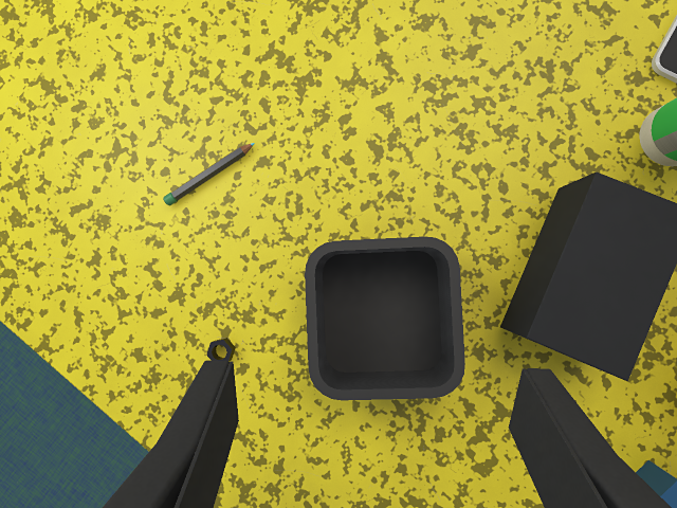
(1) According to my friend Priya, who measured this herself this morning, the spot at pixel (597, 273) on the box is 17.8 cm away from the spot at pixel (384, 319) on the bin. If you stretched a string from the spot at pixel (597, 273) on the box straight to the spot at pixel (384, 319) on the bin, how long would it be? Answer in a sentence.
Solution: The spot at pixel (597, 273) on the box and the spot at pixel (384, 319) on the bin are 17.8 cm apart.
